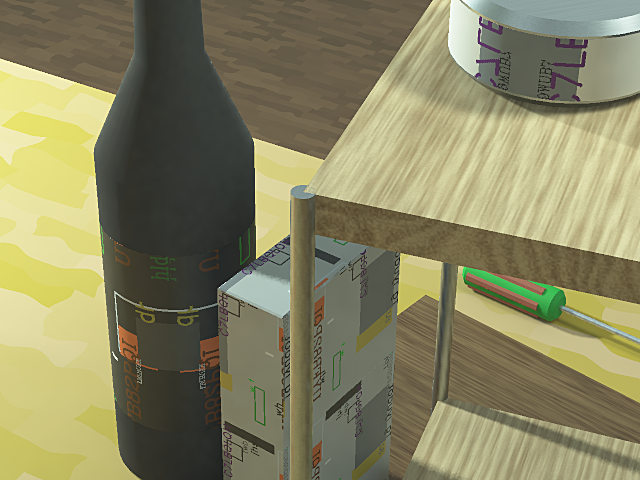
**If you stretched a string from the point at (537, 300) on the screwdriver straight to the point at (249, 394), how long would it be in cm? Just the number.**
27.7

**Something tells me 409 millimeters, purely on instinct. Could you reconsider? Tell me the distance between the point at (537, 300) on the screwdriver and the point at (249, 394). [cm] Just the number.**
27.7

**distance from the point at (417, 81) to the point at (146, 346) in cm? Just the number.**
23.8

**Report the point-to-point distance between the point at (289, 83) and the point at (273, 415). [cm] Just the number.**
180

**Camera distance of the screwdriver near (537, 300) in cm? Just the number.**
91.1

